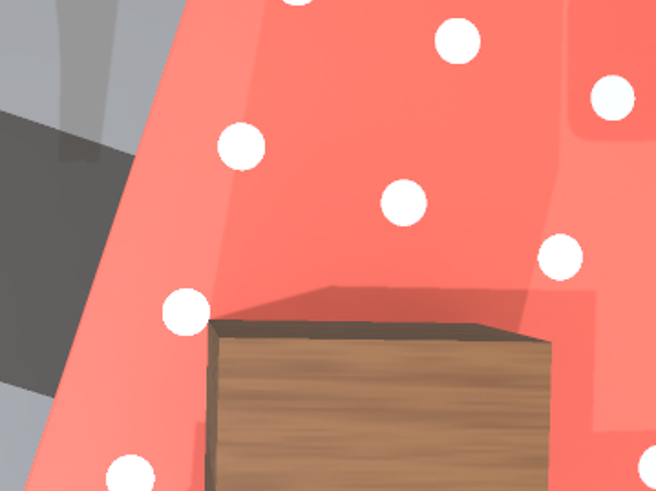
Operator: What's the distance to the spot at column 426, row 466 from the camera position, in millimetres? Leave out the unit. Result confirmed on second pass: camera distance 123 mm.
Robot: 123
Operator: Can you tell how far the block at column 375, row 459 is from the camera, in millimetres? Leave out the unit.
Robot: 122
